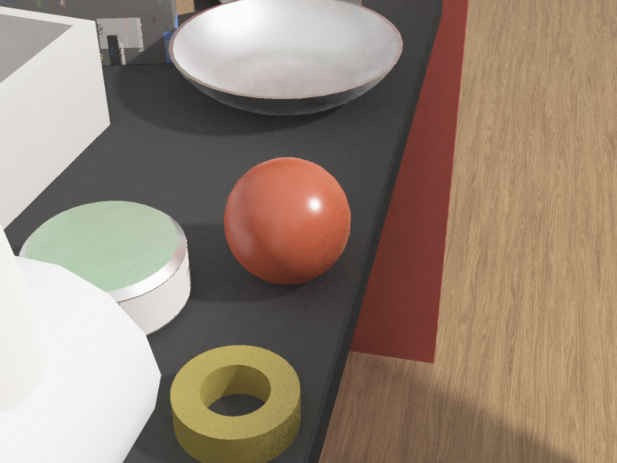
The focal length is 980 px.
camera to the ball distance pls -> 486mm.
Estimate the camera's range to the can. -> 493mm.
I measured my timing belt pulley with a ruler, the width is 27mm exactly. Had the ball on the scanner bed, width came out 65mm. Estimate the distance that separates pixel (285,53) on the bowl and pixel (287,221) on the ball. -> 285mm.
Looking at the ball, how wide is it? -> 65mm.
